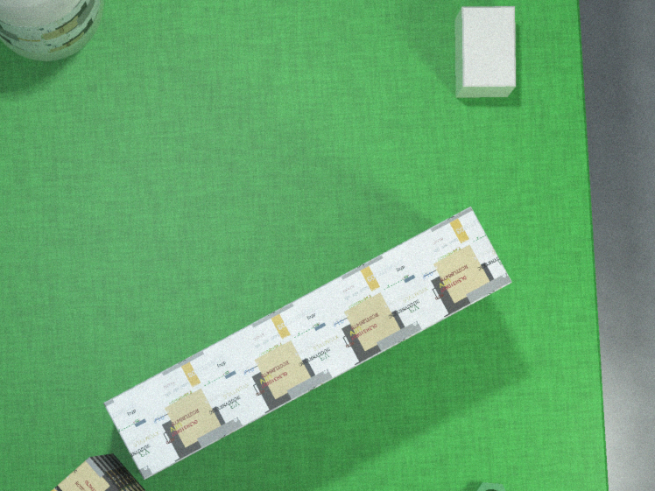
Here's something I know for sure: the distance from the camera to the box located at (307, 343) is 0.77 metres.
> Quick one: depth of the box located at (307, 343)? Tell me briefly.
0.77 metres from the camera.
